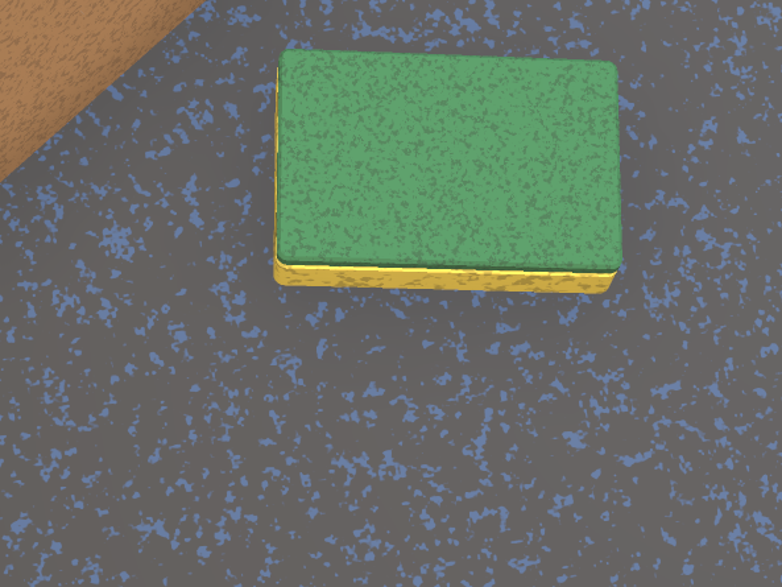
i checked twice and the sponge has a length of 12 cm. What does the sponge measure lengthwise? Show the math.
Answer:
Physical span = 12.0 cm (your figure)
There's nothing to calculate: the length is 12.0 cm.
